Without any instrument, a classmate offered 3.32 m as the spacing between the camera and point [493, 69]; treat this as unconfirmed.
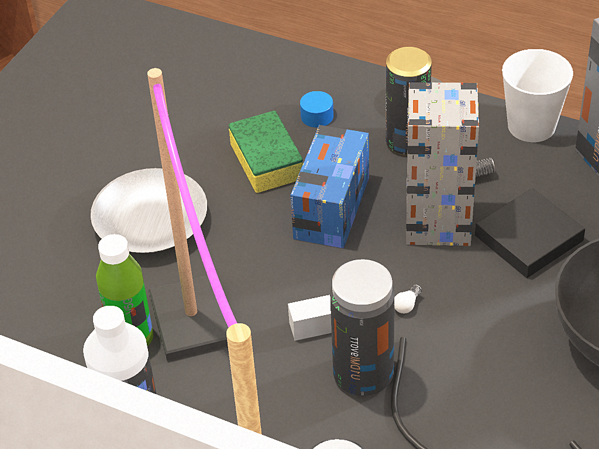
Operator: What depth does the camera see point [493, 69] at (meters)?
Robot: 3.18 m.
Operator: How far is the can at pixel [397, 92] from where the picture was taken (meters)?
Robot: 1.64 m.
